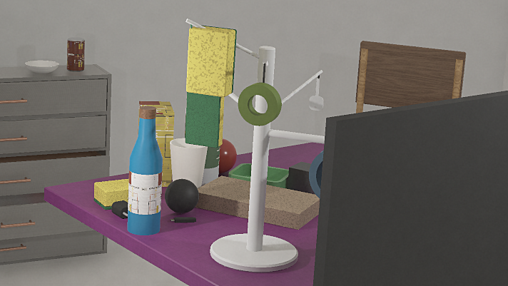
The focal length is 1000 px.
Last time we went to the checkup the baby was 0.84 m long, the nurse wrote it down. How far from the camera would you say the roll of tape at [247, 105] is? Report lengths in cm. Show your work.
Real span ≈ 6.7 cm
Endpoints: (240, 113), (278, 94)
Span in pixels = √((278 − 240)² + (113 − 94)²) = 42 px
Depth = focal length × real span ÷ span in pixels = 1000 × 6.7 ÷ 42 = 159.5 cm
